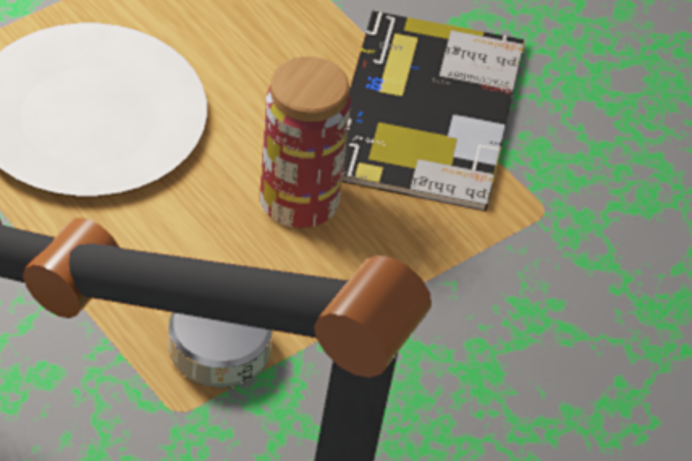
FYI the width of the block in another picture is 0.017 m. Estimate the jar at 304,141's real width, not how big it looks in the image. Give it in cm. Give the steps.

Distance ≈ 190.5 cm
Edges: (265, 139), (345, 145)
Span in pixels = sqrt((345 - 265)^2 + (145 - 139)^2) = 80 px
Focal length ≈ 2290 px
Physical span = distance * span in pixels / focal length = 190.5 * 80 / 2290 = 6.7 cm
